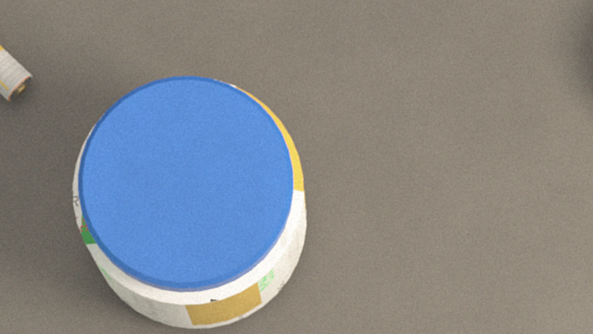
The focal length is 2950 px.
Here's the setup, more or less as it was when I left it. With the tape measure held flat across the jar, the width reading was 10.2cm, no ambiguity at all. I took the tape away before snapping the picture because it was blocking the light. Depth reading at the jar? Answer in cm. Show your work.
True span ~ 10.2 cm (your figure)
Opposite edges: (86, 244), (299, 159)
Apparent span = sqrt((299 - 86)**2 + (244 - 159)**2) = 229 px
Distance from the camera = focal length * true span / apparent span = 2950 * 10.2 / 229 = 131.4 cm
